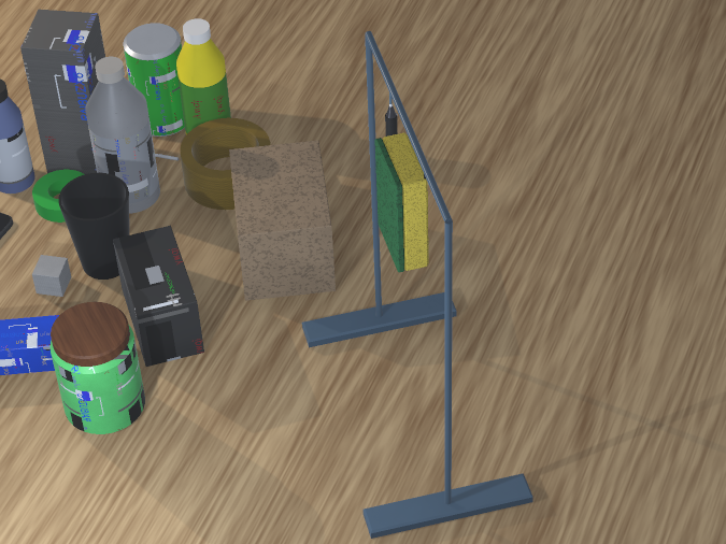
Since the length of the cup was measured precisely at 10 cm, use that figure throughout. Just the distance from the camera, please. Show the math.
True span = 10.0 cm, as given
Opposite edges: (92, 173), (95, 277)
Span in the image = √((95 − 92)² + (277 − 173)²) = 104 px
Focal length ≈ 1820 px
Depth = focal length × true span ÷ span in the image = 1820 × 10.0 ÷ 104 = 175.0 cm
